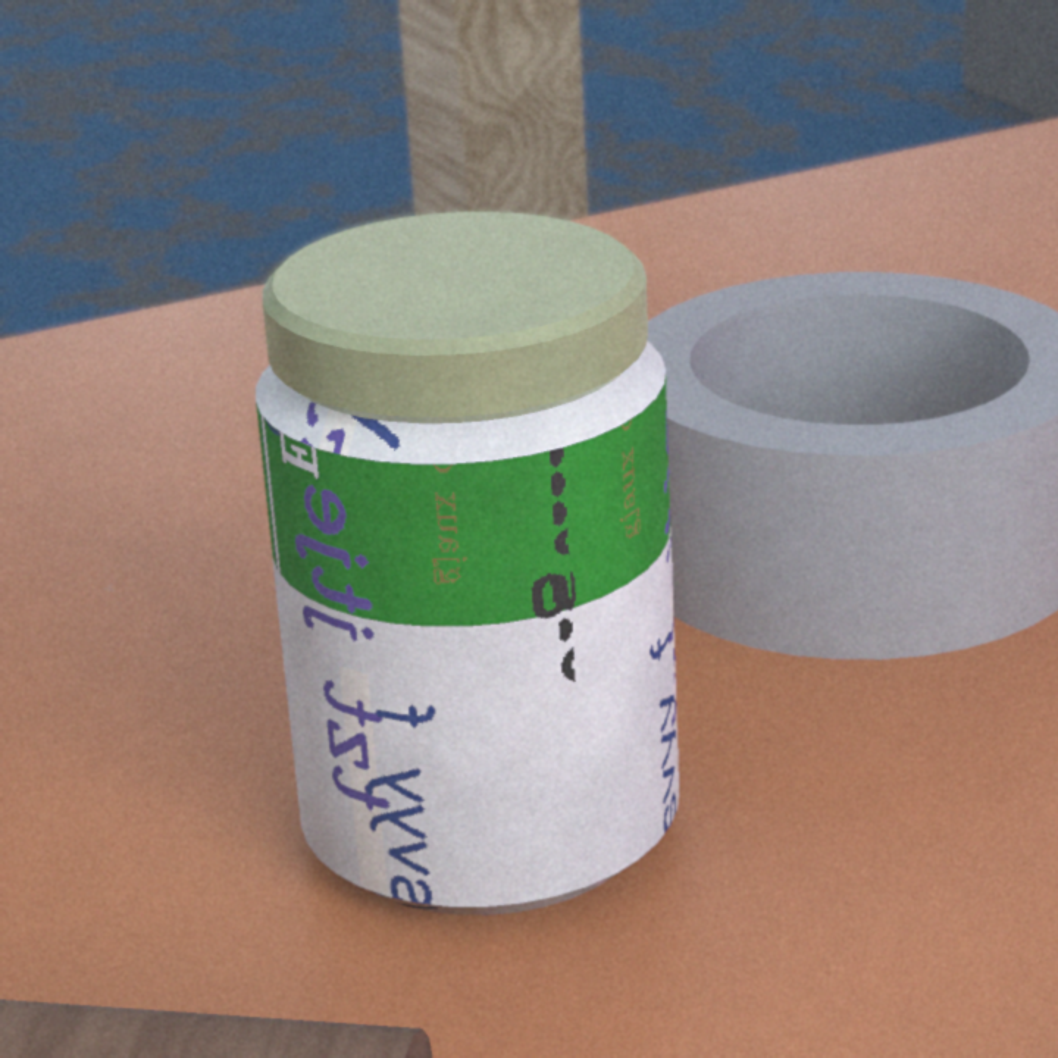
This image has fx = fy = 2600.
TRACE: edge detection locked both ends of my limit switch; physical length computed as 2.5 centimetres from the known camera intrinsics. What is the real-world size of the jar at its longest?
12.7 centimetres.
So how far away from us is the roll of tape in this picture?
53.8 centimetres.
